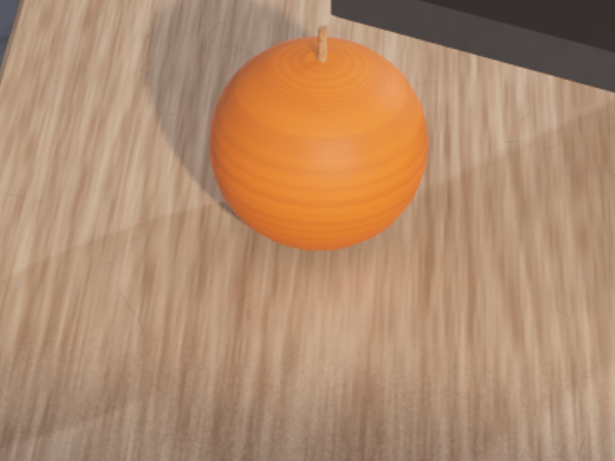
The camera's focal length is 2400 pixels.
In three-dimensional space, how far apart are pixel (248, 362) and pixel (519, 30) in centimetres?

12.1cm.

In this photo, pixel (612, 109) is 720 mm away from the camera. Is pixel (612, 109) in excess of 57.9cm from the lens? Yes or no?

Yes.

